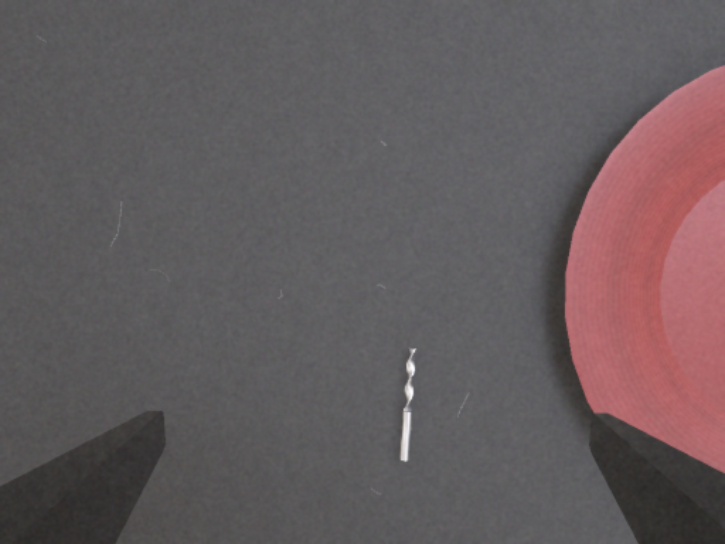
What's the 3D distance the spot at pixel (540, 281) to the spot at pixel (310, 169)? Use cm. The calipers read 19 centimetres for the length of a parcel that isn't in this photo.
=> Approx. 13.7 centimetres.
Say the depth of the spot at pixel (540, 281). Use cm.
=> Approx. 35.3 centimetres.
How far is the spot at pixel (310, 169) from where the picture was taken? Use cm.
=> Approx. 35.6 centimetres.
